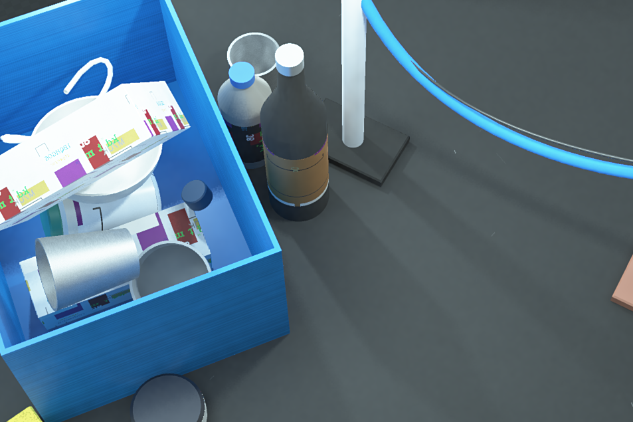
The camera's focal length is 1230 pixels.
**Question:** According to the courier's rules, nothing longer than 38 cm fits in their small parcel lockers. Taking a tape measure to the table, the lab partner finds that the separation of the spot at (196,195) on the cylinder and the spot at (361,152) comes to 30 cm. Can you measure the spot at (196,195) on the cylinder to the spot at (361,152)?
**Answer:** 30 cm

